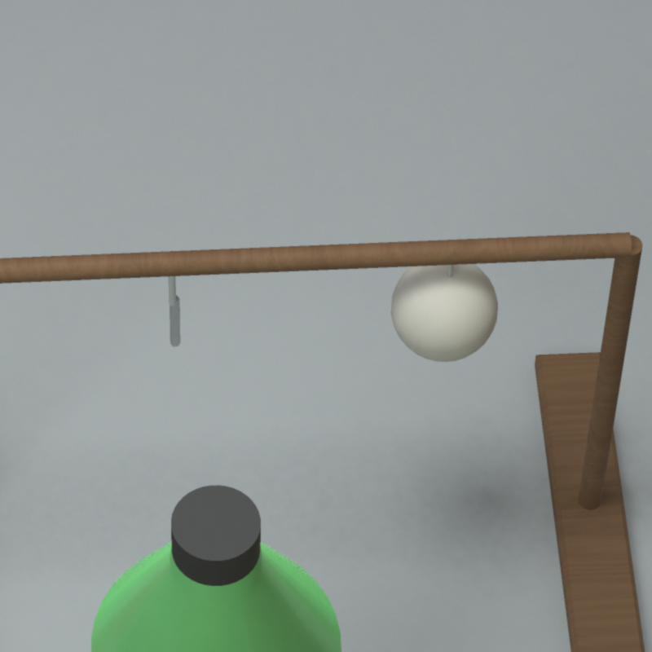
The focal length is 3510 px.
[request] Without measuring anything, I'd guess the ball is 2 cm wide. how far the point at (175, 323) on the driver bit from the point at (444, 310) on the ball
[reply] 11 cm
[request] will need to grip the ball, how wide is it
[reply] 4 cm
